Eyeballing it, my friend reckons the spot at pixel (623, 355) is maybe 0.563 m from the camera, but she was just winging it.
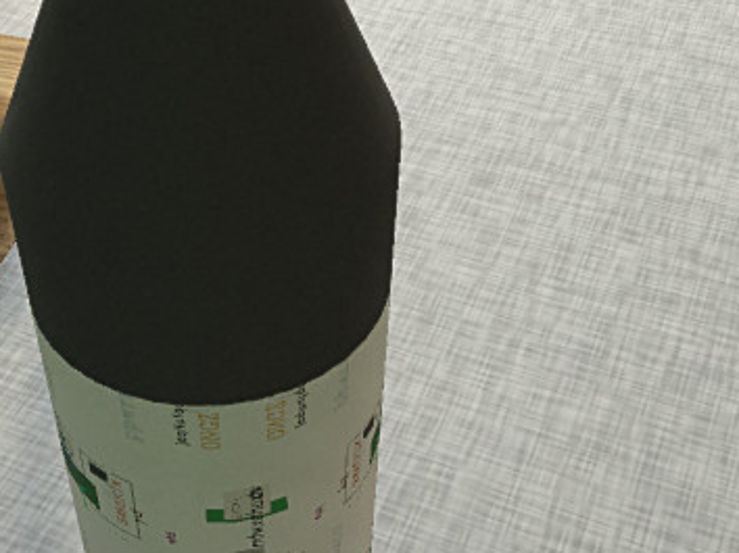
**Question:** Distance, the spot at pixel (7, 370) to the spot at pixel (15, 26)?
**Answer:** around 0.216 m

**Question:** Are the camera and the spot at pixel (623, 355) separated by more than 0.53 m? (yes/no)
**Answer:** no

